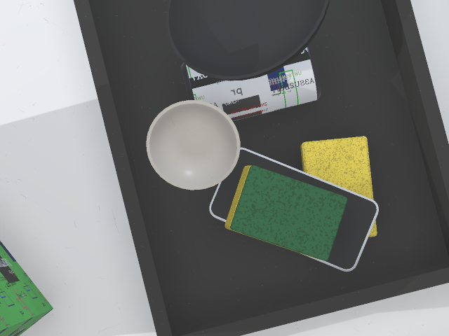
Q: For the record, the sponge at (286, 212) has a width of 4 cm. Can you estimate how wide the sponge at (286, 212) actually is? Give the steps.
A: Real span ≈ 4.0 cm (your figure)
Answer: 4.0 cm
